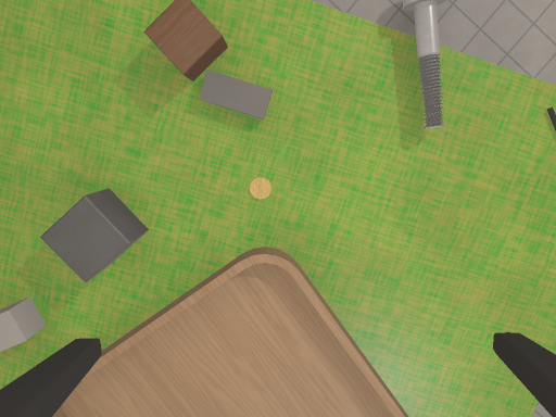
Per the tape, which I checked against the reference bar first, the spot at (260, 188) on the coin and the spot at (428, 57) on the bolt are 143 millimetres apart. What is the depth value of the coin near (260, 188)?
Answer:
300 millimetres
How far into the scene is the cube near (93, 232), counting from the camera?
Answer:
265 millimetres
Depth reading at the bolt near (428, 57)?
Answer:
270 millimetres
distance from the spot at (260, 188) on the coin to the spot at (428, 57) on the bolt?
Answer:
143 millimetres
